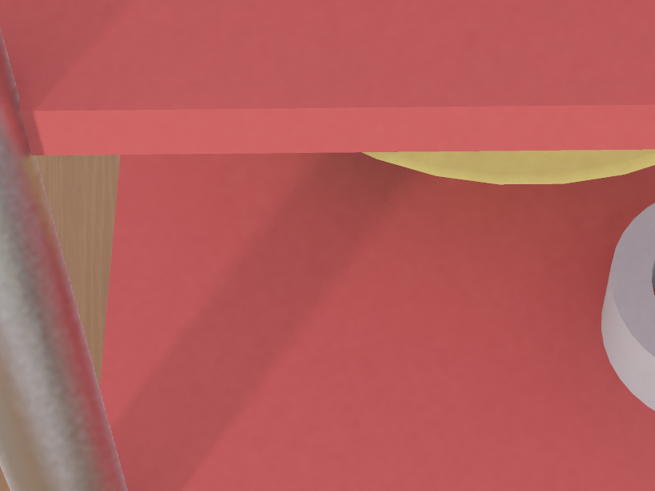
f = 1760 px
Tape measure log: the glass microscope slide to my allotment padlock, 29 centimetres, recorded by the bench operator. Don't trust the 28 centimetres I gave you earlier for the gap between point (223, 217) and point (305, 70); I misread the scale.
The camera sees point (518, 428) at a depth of 36.4 centimetres.
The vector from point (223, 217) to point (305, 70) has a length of 15.9 centimetres.
